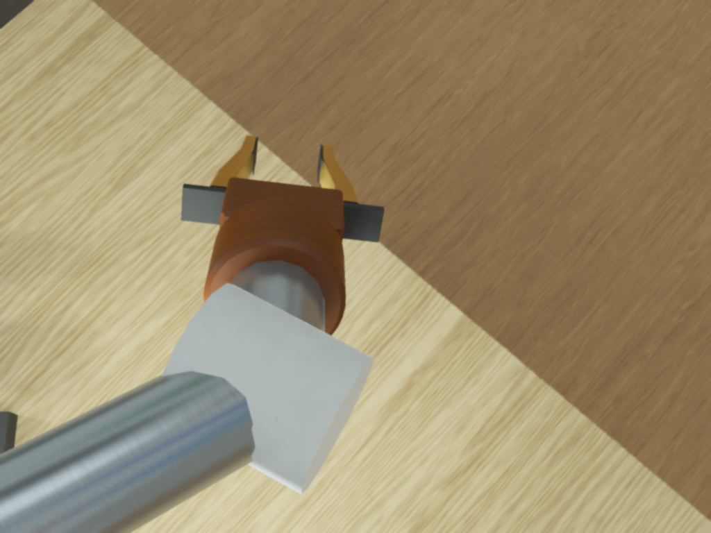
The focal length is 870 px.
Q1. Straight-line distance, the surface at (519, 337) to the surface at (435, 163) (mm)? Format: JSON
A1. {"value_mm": 383}

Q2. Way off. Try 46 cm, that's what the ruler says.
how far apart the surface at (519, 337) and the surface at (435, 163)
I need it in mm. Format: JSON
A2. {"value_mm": 460}

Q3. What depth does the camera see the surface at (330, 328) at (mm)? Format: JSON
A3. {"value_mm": 555}

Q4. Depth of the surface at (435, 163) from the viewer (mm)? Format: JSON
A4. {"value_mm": 2063}

